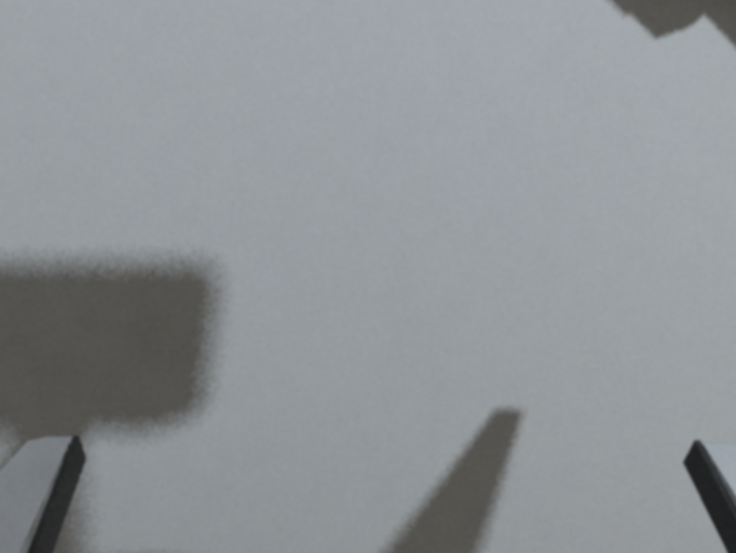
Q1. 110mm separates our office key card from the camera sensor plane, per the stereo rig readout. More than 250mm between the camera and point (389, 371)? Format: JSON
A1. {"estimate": false}

